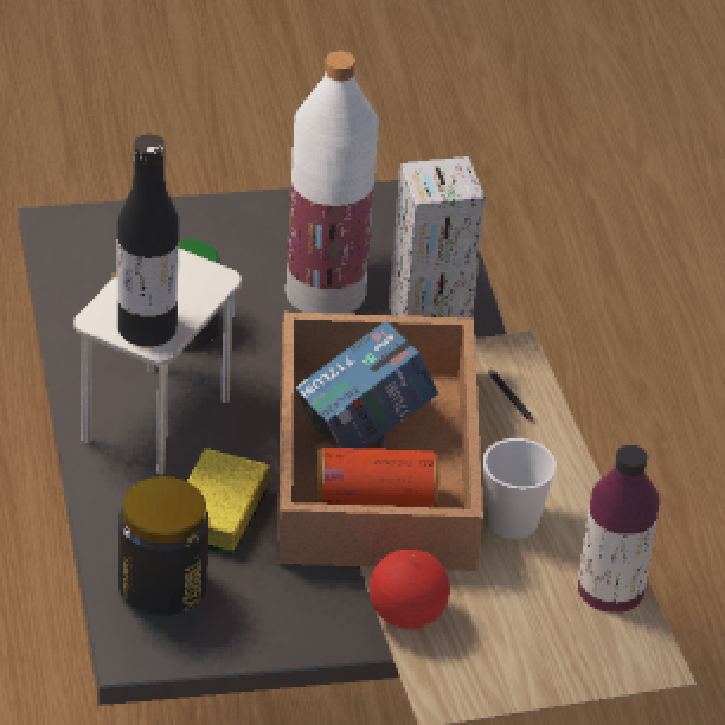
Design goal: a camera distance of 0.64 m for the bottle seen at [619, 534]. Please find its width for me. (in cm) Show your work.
Depth ~ 315.5 cm
Edges: (588, 523), (652, 534)
Apparent span = sqrt((652 - 588)**2 + (534 - 523)**2) = 65 px
Focal length ~ 3250 px
Actual span = depth * apparent span / focal length = 315.5 * 65 / 3250 = 6.3 cm
